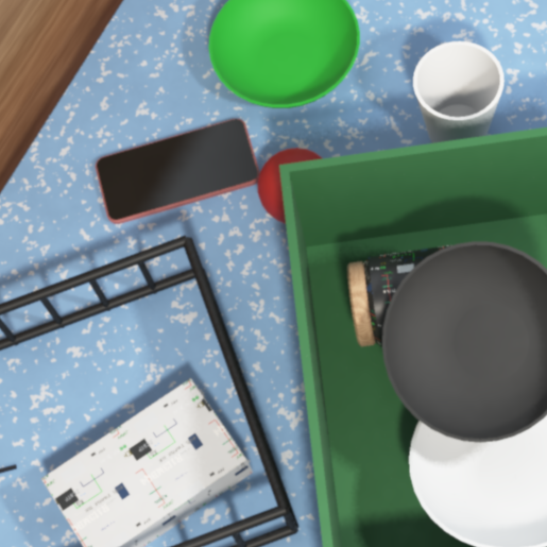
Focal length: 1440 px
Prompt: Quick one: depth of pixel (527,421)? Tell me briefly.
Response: It's roughly 47 inches from the lens.

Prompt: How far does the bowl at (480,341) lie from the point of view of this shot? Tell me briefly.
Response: Roughly 48.9 inches.

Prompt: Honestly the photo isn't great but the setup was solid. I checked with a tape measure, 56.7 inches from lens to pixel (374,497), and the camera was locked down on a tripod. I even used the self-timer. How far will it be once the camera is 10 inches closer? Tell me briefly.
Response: It works out to 46.7 inches.

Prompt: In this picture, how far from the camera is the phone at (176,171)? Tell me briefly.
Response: Depth: 62.9 inches.

